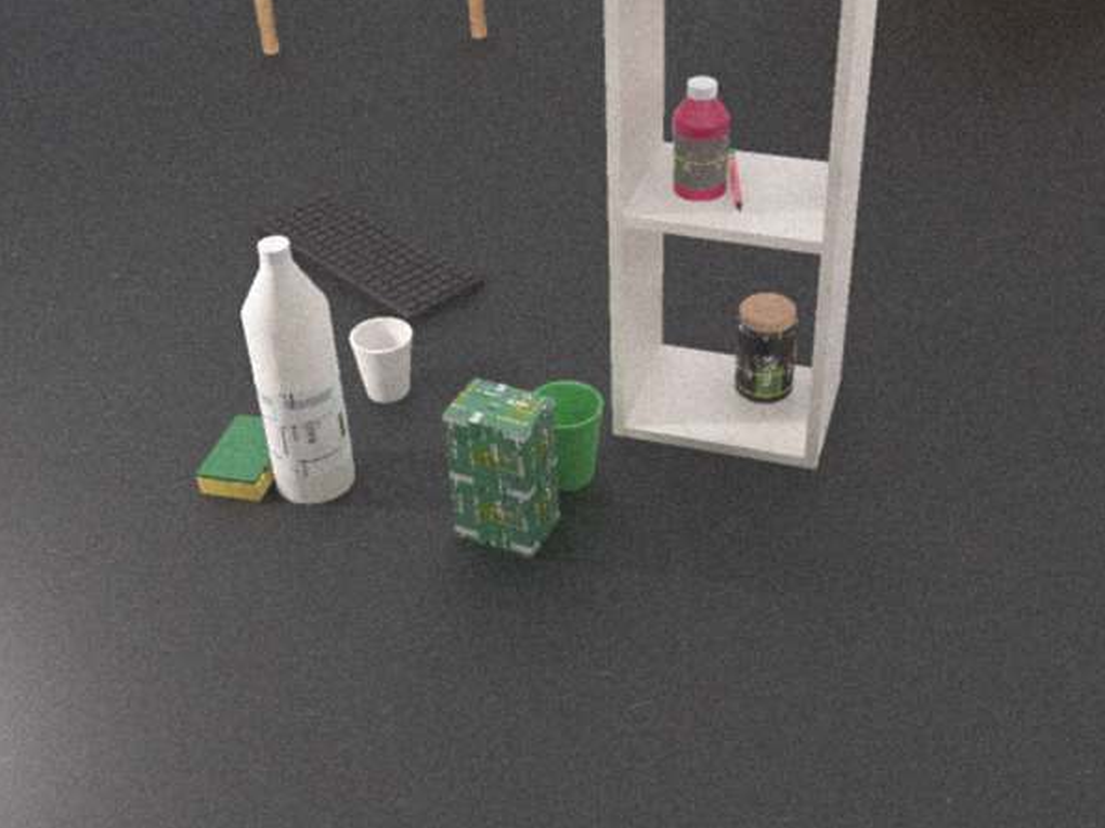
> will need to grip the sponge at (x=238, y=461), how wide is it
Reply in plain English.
The width across the sponge at (x=238, y=461) works out to 0.07 m.
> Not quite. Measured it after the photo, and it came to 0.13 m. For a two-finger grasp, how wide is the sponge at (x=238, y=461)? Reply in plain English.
Width-wise, the sponge at (x=238, y=461) comes in at 0.13 m.
